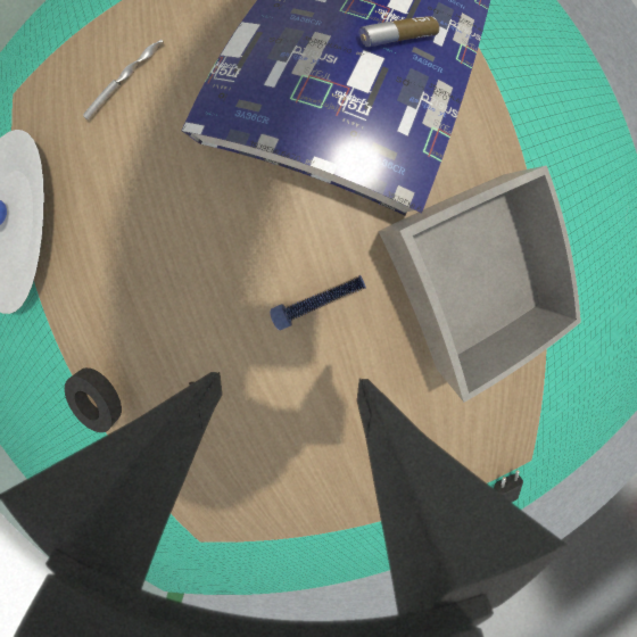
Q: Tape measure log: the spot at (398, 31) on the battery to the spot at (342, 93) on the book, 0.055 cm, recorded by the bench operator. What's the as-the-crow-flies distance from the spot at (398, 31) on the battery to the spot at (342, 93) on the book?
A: I think there's been a mix-up: it looks like 5.7 cm, not 0.055 cm.
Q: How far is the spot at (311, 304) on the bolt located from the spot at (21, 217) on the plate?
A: about 29.5 cm
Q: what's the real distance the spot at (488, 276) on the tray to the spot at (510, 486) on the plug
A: about 25.3 cm
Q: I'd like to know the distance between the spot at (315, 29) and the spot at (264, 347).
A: about 21.7 cm
